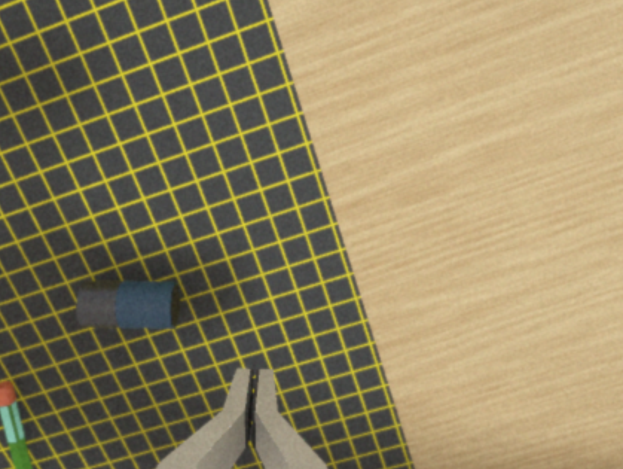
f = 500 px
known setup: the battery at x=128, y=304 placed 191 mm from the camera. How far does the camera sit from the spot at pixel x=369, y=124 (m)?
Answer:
0.193 m.
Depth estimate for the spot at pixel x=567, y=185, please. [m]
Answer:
0.204 m.
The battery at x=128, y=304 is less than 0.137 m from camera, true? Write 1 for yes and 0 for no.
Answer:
0
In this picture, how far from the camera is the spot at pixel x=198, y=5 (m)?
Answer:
0.178 m.
